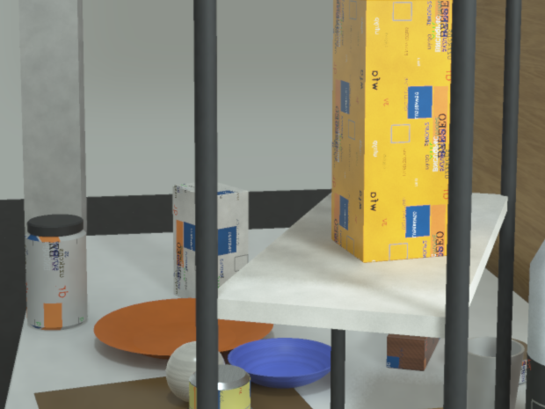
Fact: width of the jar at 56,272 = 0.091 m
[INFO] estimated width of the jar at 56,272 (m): 0.091
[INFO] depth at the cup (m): 1.378
